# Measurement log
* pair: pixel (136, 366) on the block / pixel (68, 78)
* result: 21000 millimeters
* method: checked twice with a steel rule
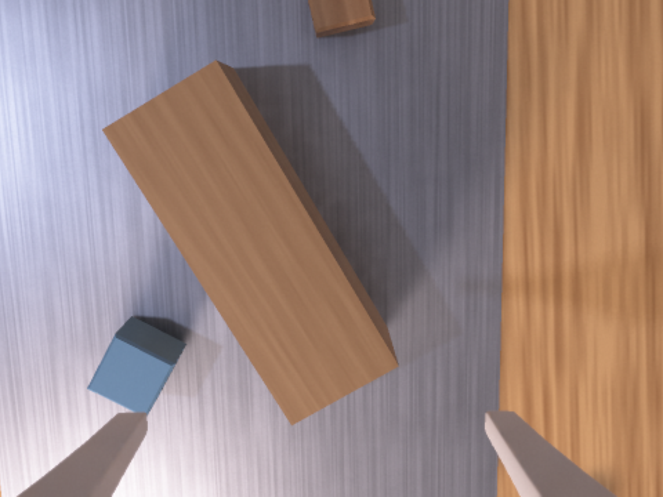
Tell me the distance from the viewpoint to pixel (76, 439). roughly 317 millimeters
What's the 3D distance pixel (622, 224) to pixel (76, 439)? roughly 256 millimeters
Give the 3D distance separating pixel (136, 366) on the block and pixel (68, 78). About 119 millimeters, going by the photo. Is 21000 millimeters a typo?
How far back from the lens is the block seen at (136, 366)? roughly 283 millimeters
